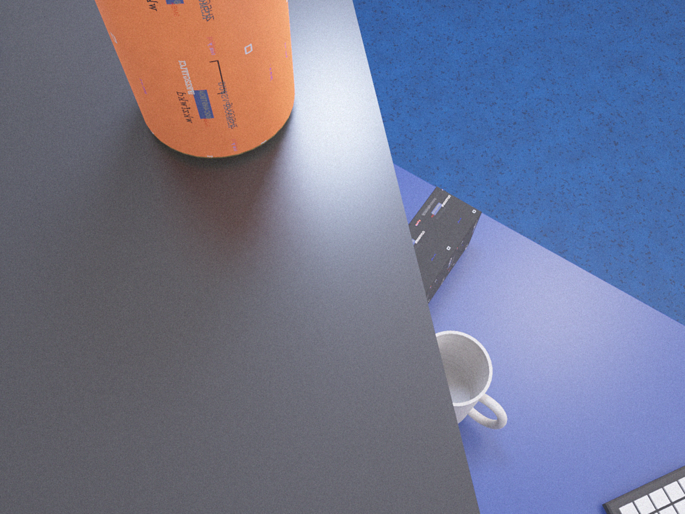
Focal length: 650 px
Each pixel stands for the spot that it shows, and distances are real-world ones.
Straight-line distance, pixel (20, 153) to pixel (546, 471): 63.7 centimeters.
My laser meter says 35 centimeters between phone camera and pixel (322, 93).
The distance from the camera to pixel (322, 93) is 35 centimeters.
